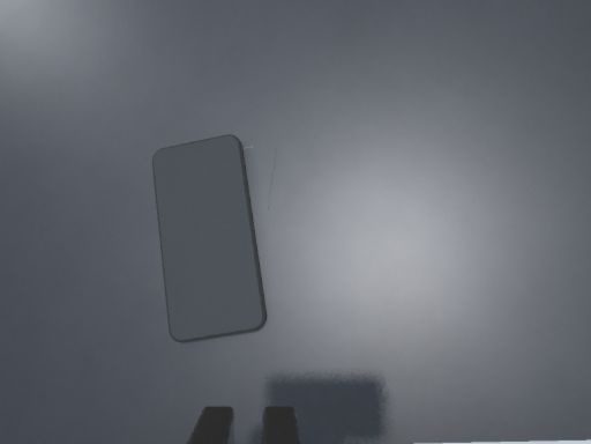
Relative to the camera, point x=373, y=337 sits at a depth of 32.6 centimetres.
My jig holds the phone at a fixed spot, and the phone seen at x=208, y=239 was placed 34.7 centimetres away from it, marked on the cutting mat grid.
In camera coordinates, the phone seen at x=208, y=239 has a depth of 34.7 centimetres.
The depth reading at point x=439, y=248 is 33.1 centimetres.
